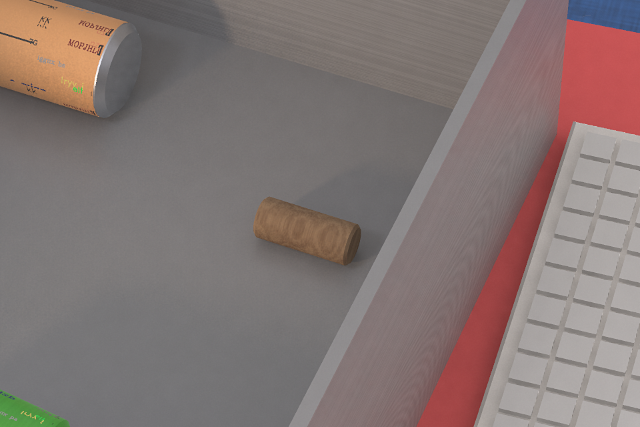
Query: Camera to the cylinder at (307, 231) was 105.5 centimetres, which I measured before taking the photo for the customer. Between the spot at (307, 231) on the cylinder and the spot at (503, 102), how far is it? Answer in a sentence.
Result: I get 11.8 centimetres.
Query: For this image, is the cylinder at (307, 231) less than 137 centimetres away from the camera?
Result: Yep
